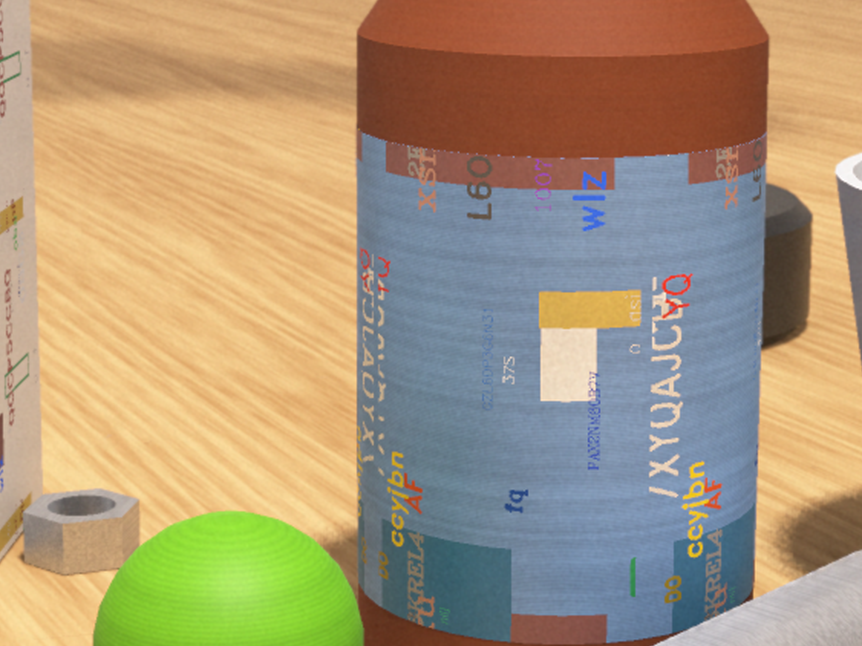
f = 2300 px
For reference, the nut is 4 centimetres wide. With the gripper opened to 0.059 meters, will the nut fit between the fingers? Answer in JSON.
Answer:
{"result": true}
